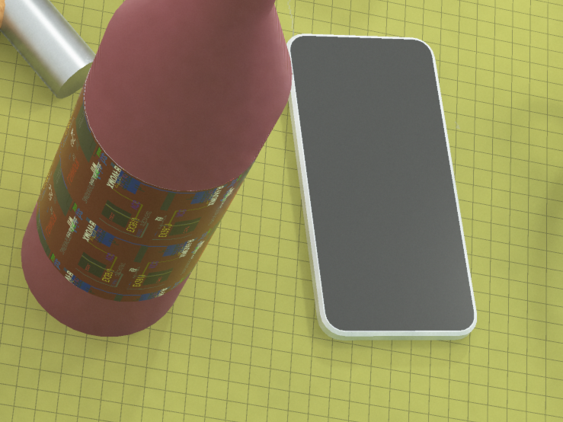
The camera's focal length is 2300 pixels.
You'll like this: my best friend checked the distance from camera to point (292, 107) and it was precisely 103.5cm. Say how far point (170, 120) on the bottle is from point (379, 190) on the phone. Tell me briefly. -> 23.2cm
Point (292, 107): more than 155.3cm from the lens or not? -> no
